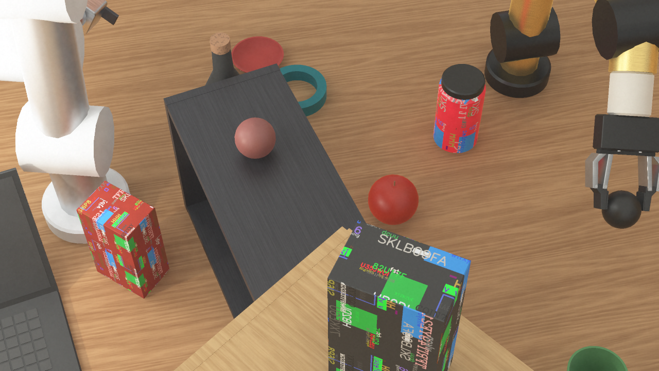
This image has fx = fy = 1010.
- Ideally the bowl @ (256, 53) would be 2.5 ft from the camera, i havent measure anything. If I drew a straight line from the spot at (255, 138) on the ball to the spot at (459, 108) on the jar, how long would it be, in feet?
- 1.4 ft
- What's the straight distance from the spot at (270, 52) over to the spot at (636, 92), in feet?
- 2.4 ft
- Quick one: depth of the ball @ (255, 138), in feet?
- 4.5 ft
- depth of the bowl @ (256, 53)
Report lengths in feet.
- 6.2 ft
